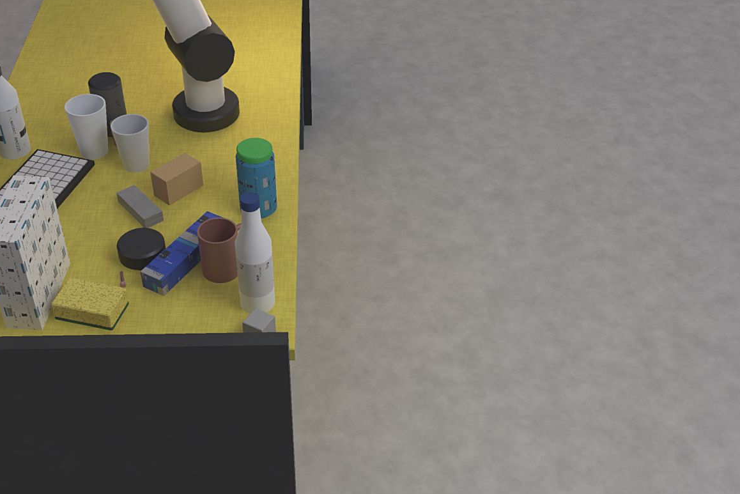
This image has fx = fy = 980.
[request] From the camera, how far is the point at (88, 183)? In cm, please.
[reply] 194.2 cm
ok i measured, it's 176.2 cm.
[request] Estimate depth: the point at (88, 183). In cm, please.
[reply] 176.2 cm
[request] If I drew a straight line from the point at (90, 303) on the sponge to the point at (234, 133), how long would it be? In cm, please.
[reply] 53 cm
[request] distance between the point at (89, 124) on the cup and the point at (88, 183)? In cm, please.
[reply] 10.5 cm
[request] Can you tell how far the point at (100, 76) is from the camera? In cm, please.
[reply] 182.7 cm
